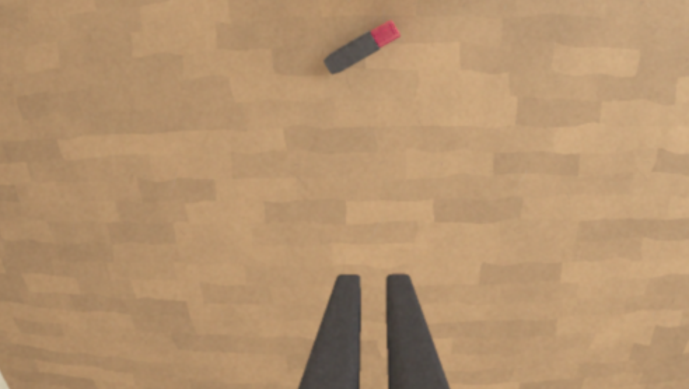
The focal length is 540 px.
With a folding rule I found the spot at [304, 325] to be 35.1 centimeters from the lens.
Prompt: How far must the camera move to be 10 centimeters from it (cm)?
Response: 25.1 centimeters.

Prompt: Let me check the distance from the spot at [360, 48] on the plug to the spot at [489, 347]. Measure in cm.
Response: 21.6 centimeters.

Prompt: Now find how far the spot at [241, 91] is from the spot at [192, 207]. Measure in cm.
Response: 8 centimeters.

